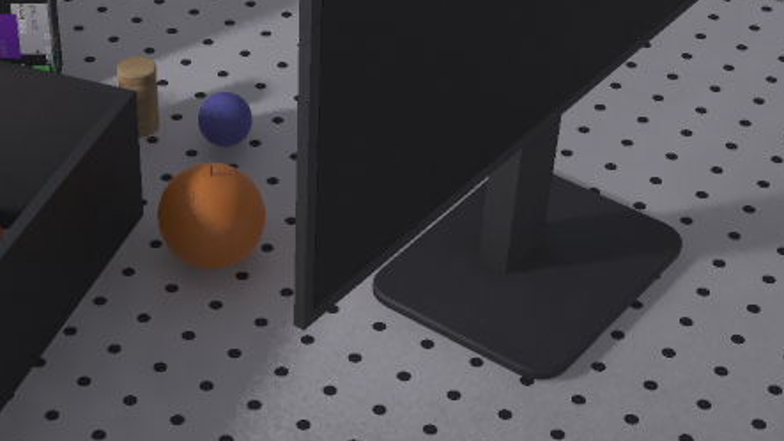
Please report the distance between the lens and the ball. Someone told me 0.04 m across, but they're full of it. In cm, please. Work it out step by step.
Physical size ≈ 4.5 cm
Opposite edges: (199, 119), (252, 119)
Apparent size = 252 - 199 = 53 px
Focal length ≈ 1590 px
Distance from the camera = focal length · physical size / apparent size = 1590 · 4.5 / 53 = 135.0 cm
